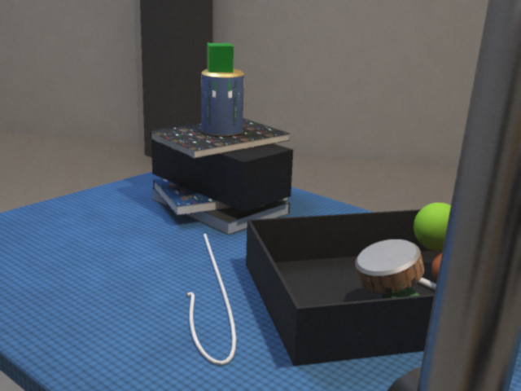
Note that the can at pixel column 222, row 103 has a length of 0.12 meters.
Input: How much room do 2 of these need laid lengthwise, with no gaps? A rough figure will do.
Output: 0.24 meters
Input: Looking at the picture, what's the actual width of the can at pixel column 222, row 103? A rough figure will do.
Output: 0.08 meters
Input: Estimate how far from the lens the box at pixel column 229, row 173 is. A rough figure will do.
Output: 1.15 meters
